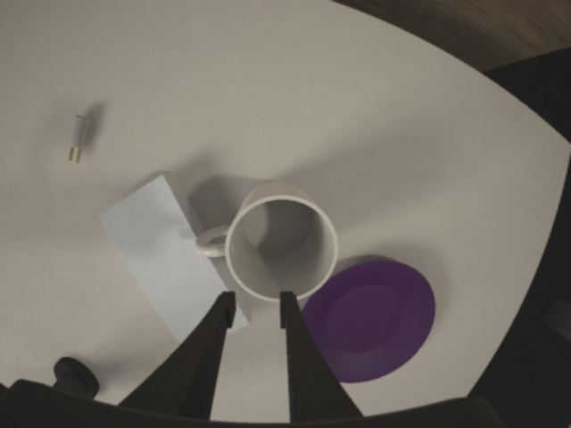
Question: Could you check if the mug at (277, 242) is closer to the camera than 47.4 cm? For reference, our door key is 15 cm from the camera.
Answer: Yes

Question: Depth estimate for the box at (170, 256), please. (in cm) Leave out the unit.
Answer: 29.9

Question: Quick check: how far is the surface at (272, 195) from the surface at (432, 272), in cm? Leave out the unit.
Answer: 27

